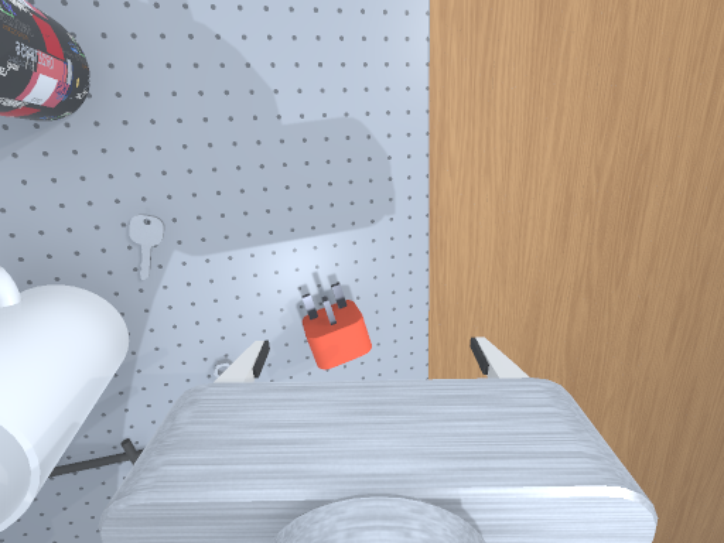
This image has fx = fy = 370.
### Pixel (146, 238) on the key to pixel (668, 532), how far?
approx. 273 cm

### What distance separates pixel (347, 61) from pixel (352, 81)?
approx. 1.2 cm

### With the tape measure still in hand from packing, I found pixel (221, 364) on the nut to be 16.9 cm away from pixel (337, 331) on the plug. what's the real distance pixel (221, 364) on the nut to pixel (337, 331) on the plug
16.9 cm

